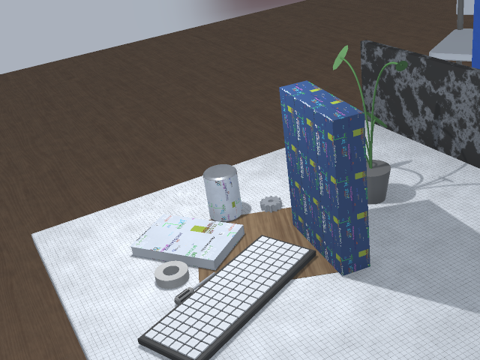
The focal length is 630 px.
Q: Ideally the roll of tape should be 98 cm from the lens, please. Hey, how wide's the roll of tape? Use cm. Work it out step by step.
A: Distance ≈ 118.6 cm
Opposite edges: (155, 278), (188, 271)
Size in pixels = √((188 - 155)² + (278 - 271)²) = 34 px
Real size = distance × size in pixels / focal length = 118.6 × 34 / 630 = 6.4 cm
